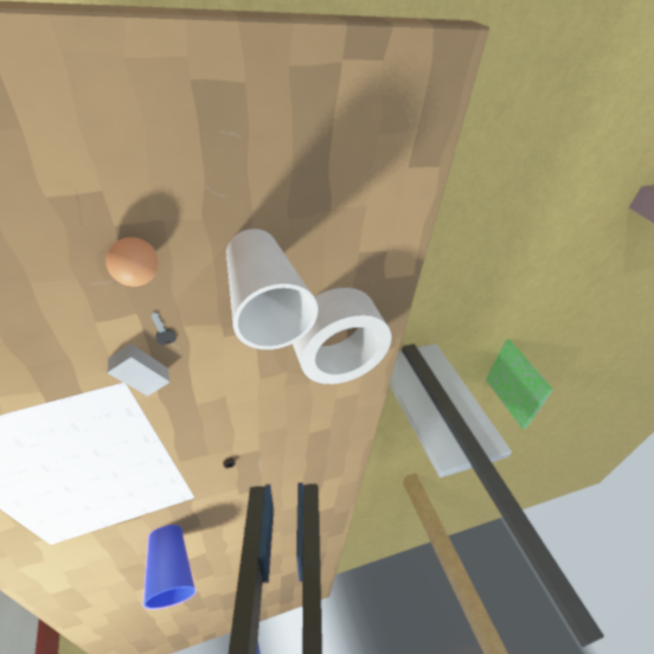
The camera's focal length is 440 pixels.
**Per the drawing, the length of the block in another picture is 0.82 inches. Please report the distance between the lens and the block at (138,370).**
Around 17.5 inches.

